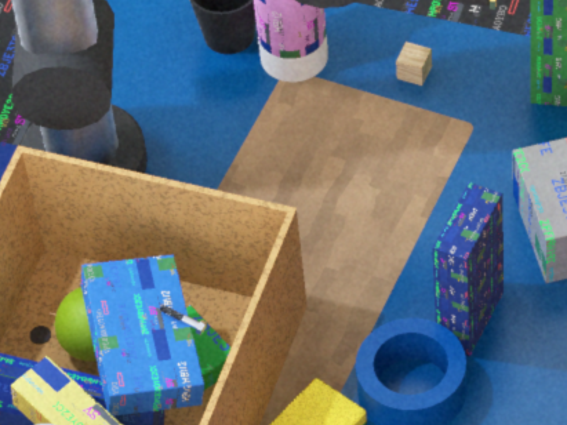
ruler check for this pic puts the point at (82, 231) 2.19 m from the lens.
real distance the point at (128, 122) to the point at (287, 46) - 0.15 m.
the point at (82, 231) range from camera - 2.19 m.
